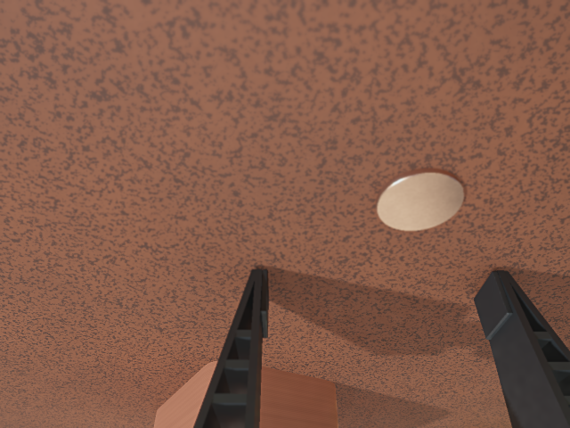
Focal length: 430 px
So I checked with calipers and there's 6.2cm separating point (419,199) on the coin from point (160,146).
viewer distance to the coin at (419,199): 10.5cm
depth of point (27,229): 11.7cm
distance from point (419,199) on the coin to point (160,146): 6.2cm
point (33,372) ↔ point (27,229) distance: 11.2cm
